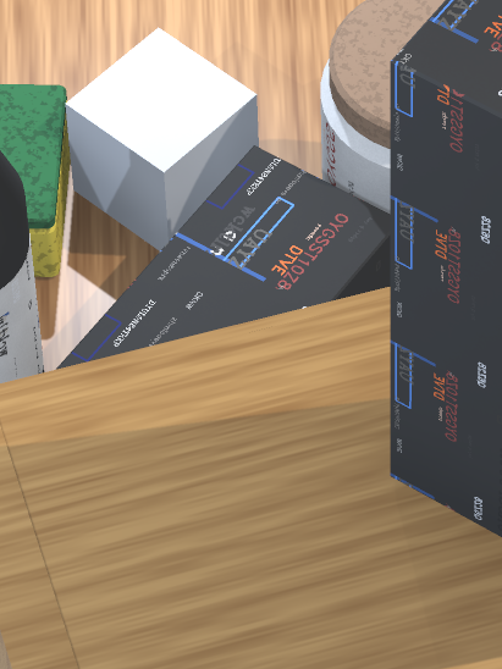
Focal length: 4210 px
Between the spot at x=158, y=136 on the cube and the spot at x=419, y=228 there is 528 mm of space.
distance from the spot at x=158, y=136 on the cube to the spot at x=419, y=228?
528 mm
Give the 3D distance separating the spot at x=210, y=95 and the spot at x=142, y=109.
28 mm
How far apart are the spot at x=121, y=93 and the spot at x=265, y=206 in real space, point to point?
96 mm
